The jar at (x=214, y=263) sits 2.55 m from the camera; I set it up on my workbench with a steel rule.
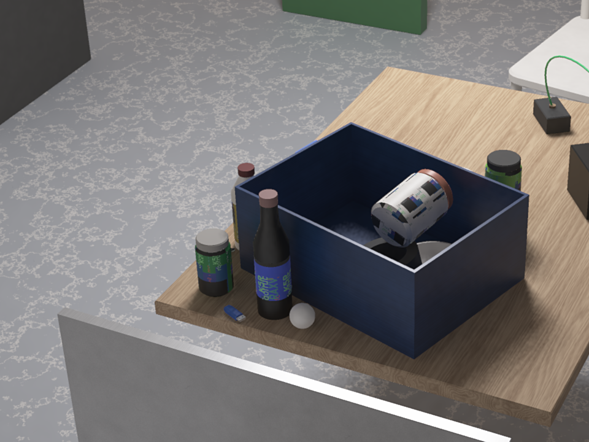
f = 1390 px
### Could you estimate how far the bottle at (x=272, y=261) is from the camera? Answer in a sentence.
The depth at the bottle at (x=272, y=261) is 2.46 m.

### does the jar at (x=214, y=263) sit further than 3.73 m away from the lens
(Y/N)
N

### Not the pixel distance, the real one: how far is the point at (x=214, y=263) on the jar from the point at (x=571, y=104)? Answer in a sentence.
In the real scene, the point at (x=214, y=263) on the jar and the point at (x=571, y=104) are separated by 1.06 m, point to point.

